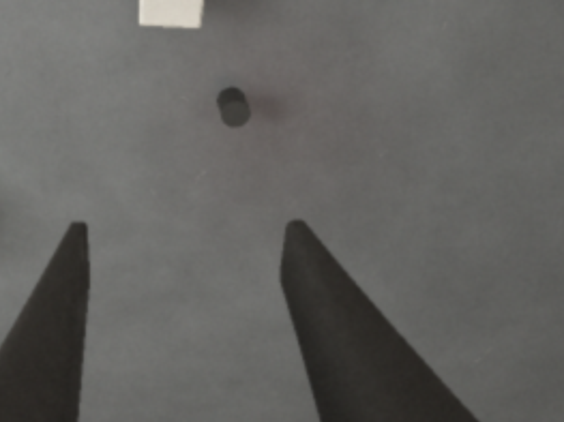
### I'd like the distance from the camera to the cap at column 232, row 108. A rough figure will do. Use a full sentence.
Relative to the camera, the cap at column 232, row 108 sits at a depth of 29 cm.

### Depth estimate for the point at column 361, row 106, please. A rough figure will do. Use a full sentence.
The z-distance from the camera to the point at column 361, row 106 is 32 cm.

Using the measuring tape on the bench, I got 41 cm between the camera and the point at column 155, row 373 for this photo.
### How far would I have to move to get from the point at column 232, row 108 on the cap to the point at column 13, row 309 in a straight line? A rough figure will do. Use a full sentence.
In the real scene, the point at column 232, row 108 on the cap and the point at column 13, row 309 are separated by 19 cm, point to point.

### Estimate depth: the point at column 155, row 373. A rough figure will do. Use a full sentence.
Along the camera's viewing axis, the point at column 155, row 373 is 41 cm out.

